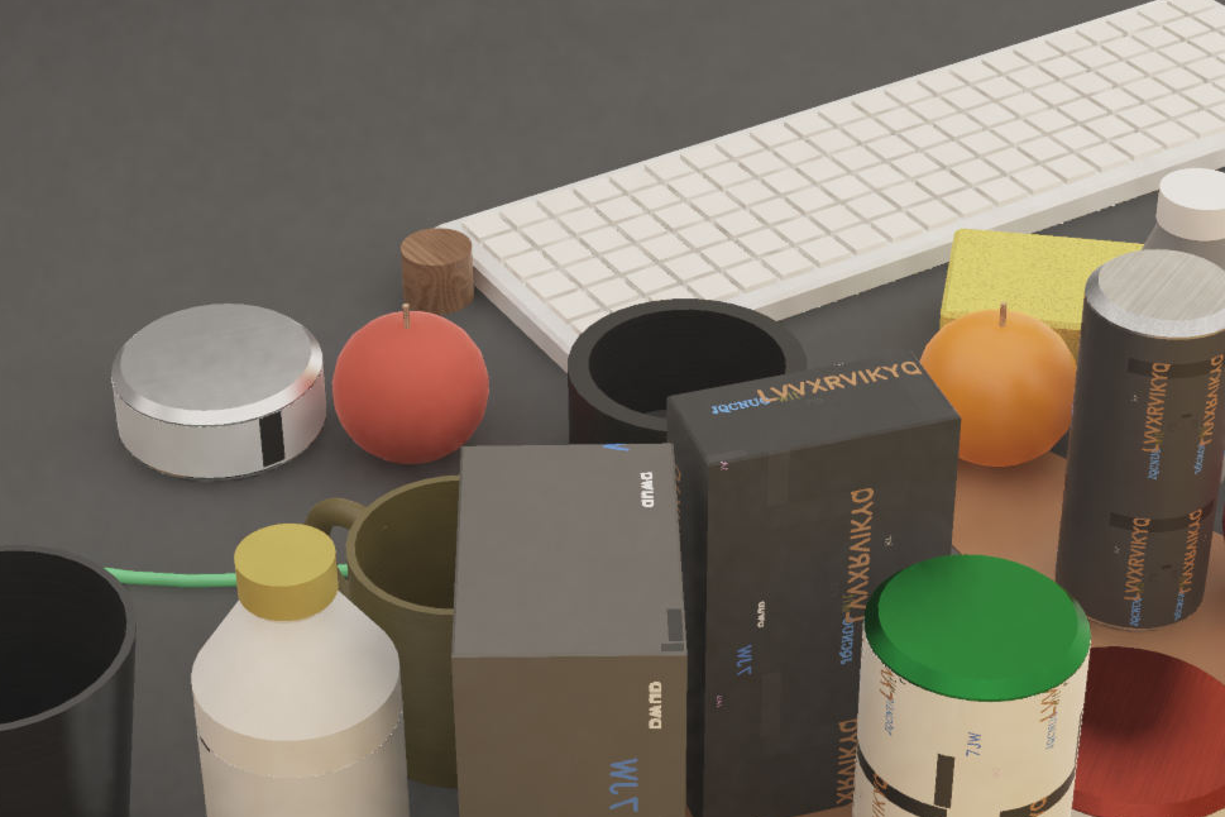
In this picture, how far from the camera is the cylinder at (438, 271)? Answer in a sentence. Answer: I'd say 46 inches.
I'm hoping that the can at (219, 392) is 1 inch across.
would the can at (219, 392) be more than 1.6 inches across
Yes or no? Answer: Yes
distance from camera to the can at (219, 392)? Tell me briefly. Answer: 42.4 inches or so.
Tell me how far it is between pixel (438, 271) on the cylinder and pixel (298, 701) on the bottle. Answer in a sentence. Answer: It comes to 15.3 inches.
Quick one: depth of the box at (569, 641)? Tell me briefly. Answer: Approximately 29.8 inches.
